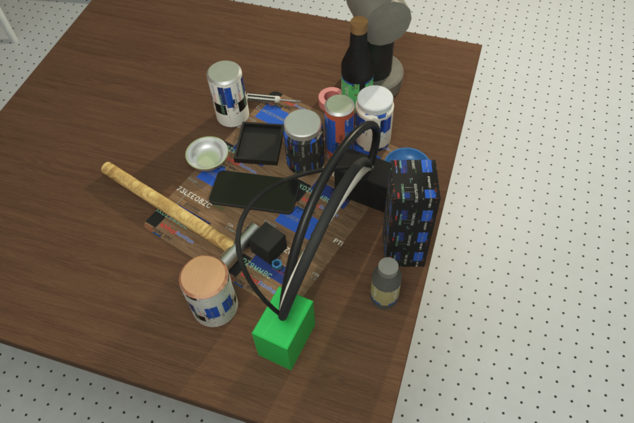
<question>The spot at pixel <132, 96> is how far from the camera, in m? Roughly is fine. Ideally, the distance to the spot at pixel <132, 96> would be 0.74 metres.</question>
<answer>1.26</answer>
